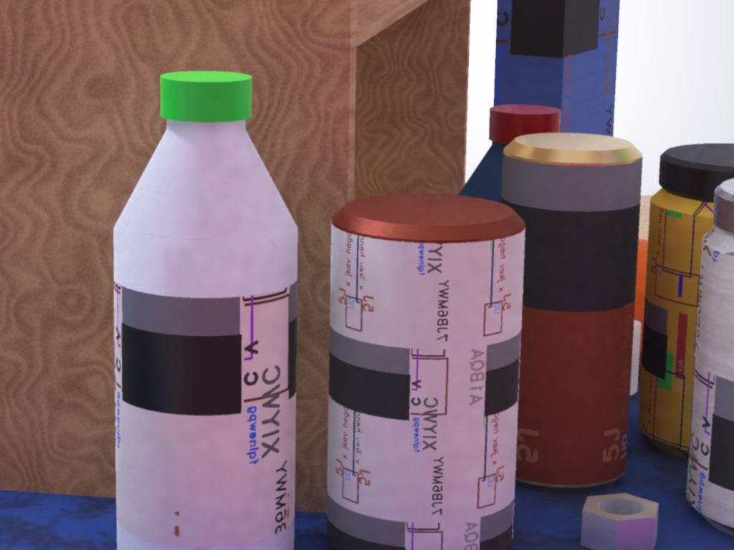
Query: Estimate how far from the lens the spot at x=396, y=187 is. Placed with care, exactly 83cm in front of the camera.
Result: 83cm
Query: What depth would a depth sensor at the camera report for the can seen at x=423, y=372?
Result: 44.5cm
